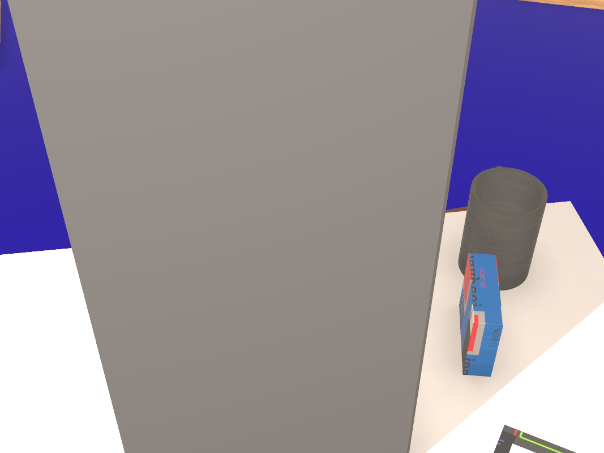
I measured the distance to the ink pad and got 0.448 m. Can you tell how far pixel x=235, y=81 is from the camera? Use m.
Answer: 0.417 m.
